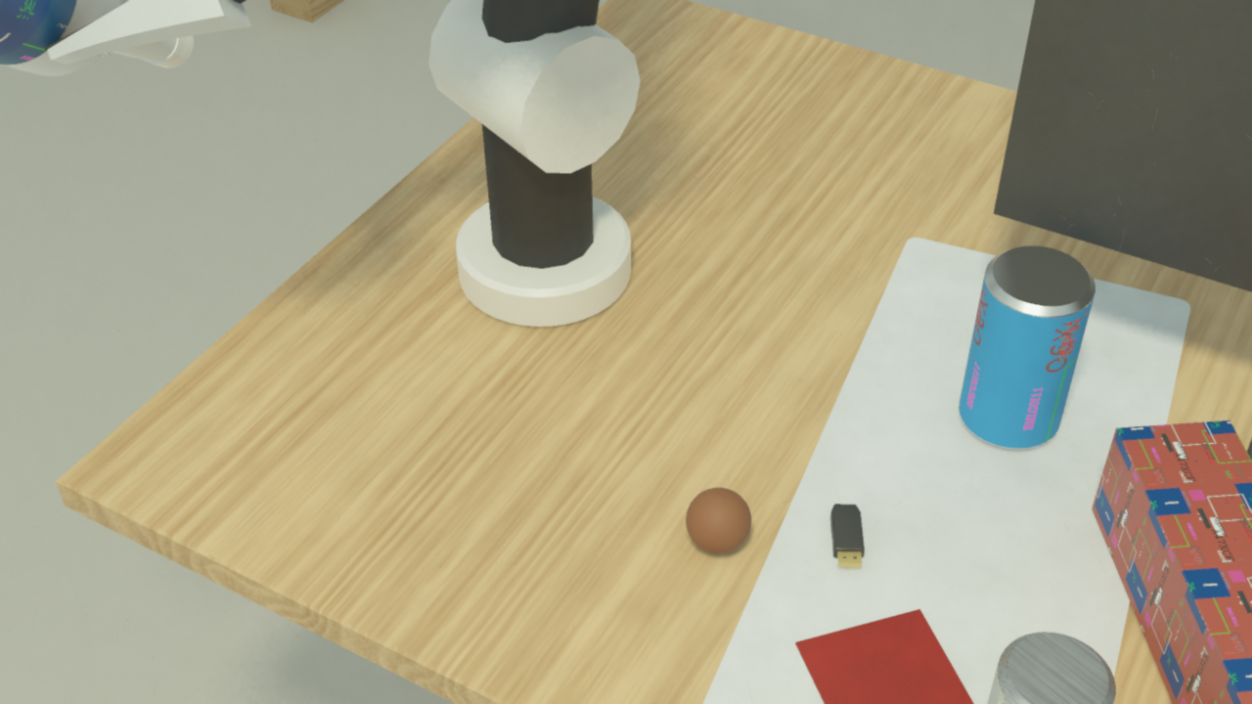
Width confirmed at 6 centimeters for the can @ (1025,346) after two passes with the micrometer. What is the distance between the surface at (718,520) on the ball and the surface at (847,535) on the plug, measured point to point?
approximately 7.7 centimeters
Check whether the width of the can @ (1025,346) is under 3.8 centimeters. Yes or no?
no
